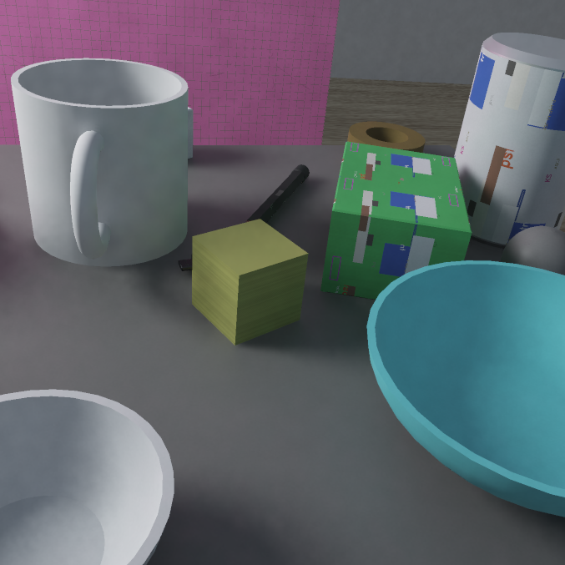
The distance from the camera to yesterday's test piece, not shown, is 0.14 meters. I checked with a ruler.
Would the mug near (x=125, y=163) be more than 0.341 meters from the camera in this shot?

No

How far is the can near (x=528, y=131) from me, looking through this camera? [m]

0.324 meters

